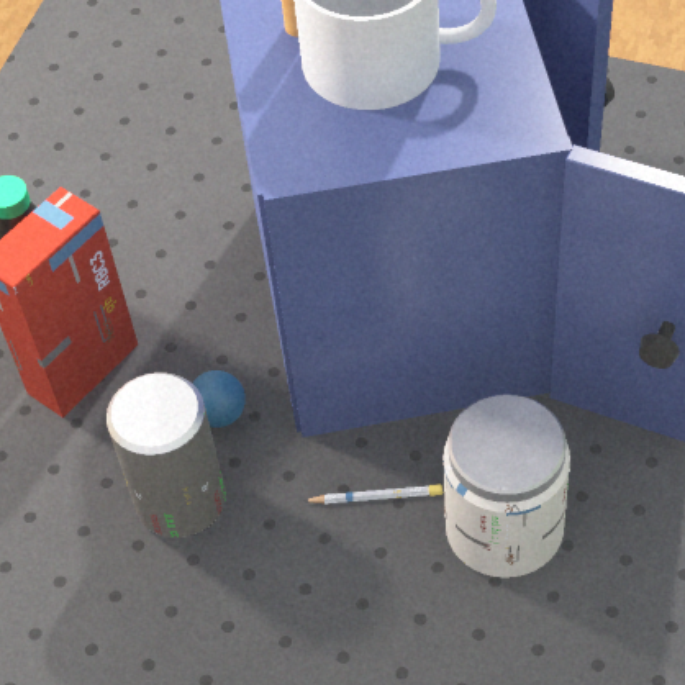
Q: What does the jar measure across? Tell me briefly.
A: 81 millimeters wide.
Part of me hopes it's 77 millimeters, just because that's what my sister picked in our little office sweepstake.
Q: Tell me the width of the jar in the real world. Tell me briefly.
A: About 81 millimeters across.
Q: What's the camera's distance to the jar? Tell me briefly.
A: Maybe 1086 millimeters.
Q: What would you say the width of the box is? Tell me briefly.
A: Somewhere near 93 millimeters.
